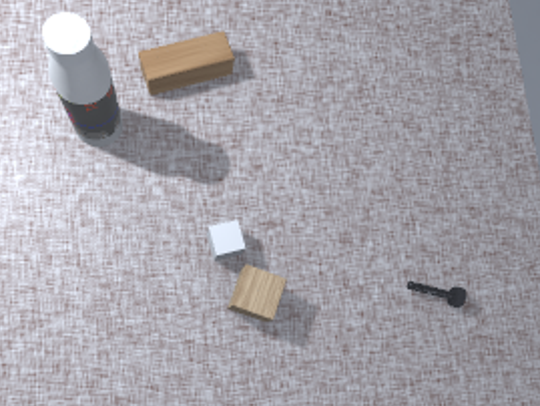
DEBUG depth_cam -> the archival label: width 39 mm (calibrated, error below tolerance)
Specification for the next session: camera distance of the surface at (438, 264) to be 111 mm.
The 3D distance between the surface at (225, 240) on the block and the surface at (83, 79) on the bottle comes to 159 mm.
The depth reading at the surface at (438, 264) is 441 mm.
